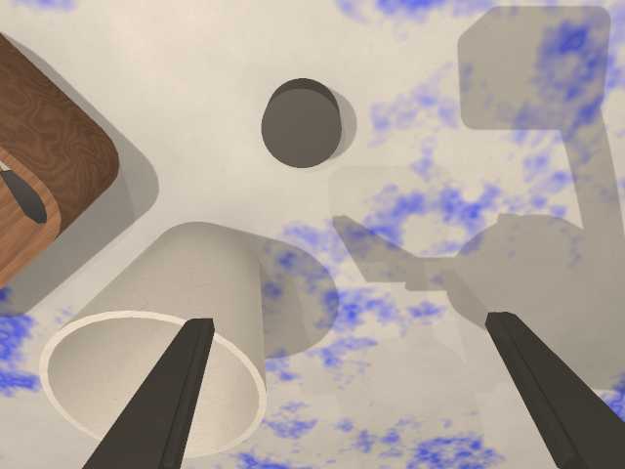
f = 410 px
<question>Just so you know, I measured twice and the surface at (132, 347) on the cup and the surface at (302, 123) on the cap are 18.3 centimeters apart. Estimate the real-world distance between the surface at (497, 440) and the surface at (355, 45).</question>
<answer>39.8 centimeters</answer>
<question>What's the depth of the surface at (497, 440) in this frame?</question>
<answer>41.6 centimeters</answer>
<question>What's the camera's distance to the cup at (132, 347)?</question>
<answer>27.3 centimeters</answer>
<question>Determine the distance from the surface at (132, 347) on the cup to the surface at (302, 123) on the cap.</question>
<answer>18.3 centimeters</answer>
